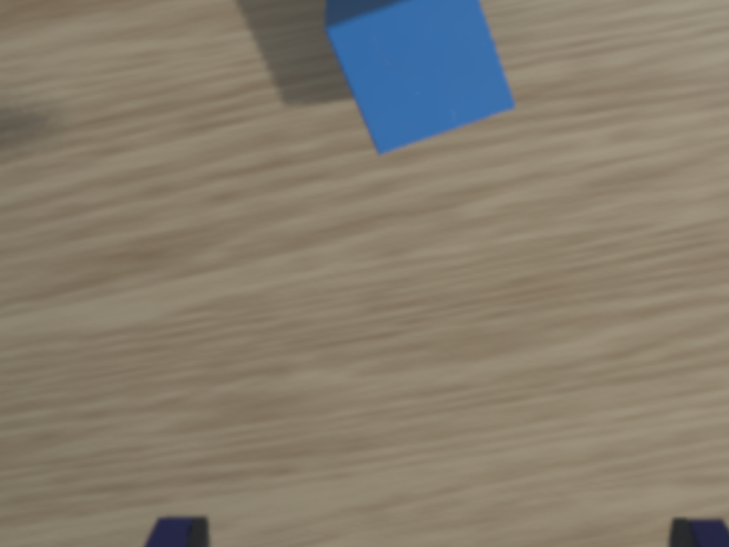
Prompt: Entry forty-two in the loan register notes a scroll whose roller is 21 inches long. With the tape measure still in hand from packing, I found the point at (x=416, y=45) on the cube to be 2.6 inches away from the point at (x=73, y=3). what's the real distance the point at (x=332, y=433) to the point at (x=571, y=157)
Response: Straight line: 3.4 inches.

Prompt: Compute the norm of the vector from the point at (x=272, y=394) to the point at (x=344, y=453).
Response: It comes to 0.9 inches.

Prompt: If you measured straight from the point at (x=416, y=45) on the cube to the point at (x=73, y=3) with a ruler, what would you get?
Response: Using the given value, 2.6 inches.

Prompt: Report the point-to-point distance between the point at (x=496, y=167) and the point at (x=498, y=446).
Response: Straight line: 2.8 inches.

